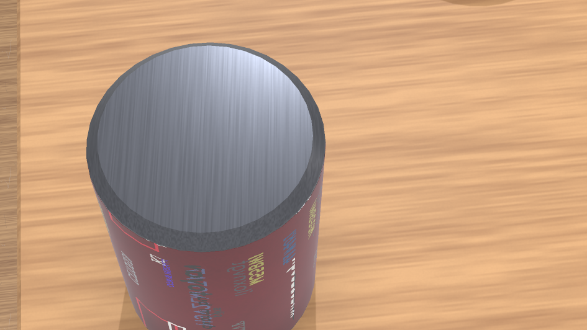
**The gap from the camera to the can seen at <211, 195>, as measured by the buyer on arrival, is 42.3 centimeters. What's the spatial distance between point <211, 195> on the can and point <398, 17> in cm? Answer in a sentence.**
Measured in 3D, the distance from point <211, 195> on the can to point <398, 17> is 26 centimeters.

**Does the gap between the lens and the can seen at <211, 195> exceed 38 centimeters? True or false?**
True

